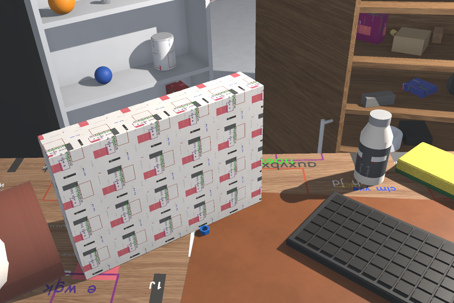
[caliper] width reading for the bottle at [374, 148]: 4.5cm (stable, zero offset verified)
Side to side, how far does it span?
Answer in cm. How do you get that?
Physical size = 4.5 cm (from the question)
Answer: 4.5 cm
